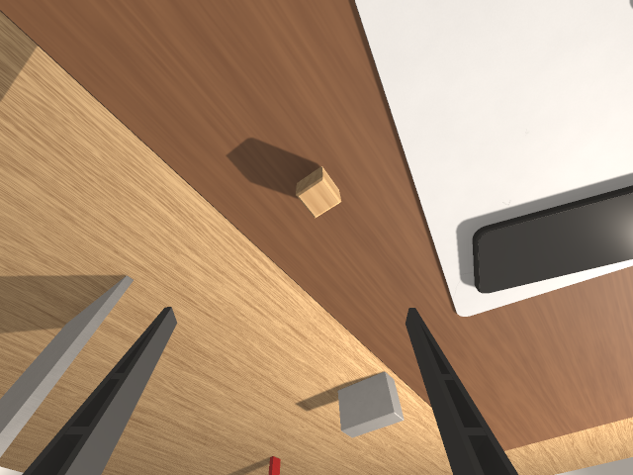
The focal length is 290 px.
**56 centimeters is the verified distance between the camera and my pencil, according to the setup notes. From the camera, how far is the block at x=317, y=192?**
Approx. 19.4 centimeters.

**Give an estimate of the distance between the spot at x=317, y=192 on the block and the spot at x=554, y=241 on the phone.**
Approx. 20.3 centimeters.

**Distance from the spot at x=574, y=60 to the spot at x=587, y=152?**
Approx. 6.8 centimeters.

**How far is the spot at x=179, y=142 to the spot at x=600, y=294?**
Approx. 40.7 centimeters.

